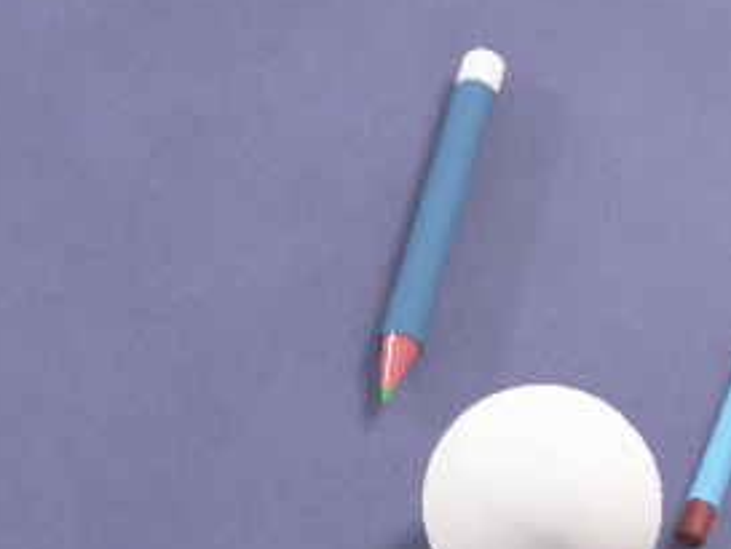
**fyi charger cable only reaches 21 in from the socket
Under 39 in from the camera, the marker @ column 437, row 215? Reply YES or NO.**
YES

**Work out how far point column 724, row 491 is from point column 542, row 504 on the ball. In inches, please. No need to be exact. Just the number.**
4

